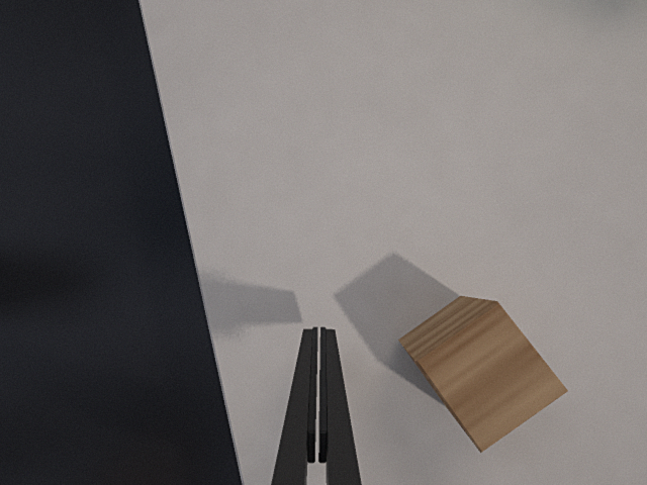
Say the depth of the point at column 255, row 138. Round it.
It's roughly 6 inches from the lens.
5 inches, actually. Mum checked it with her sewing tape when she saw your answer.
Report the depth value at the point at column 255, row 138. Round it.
Depth: 5 inches.
